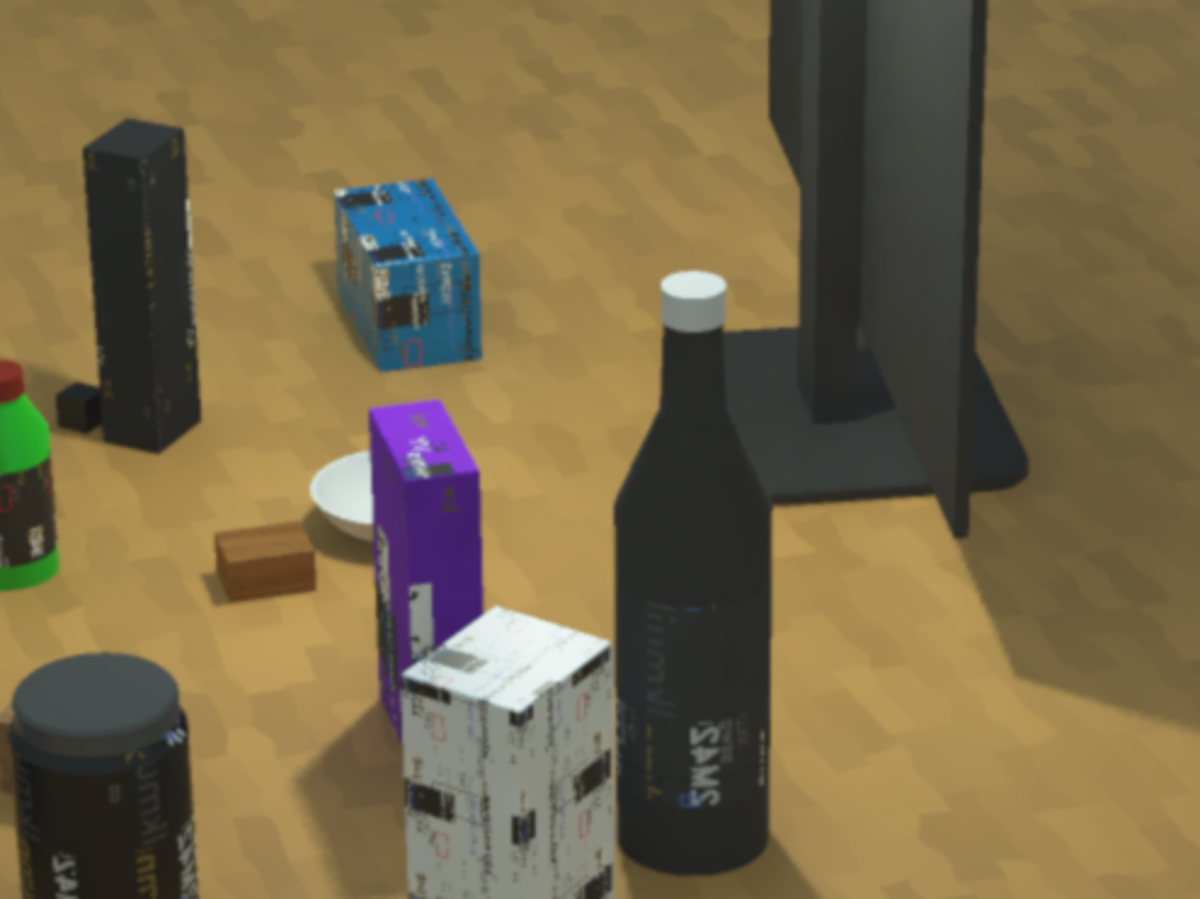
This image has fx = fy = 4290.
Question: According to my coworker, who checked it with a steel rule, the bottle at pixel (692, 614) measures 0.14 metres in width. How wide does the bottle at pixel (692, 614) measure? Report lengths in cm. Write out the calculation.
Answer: Real span = 14.0 cm (given)
Answer: 14.0 cm
